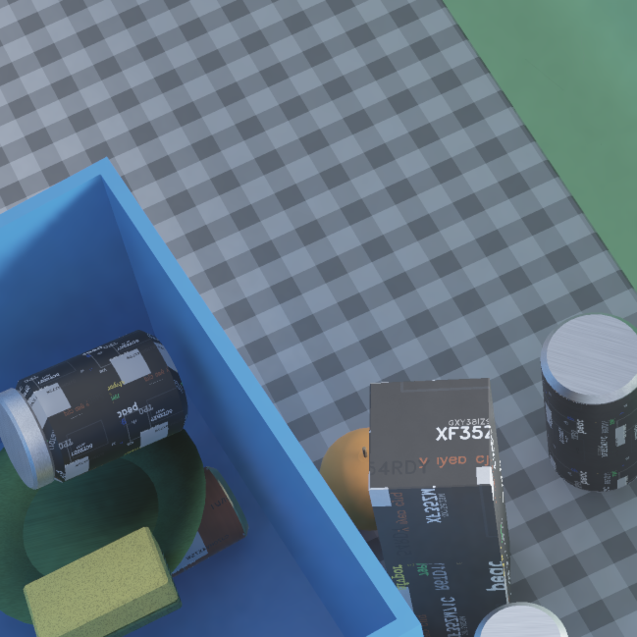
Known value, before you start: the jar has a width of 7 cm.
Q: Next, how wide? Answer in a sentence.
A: For the jar, the width is 7 cm.
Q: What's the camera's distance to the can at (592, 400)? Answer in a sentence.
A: The camera is separated from the can at (592, 400) by 152 cm.
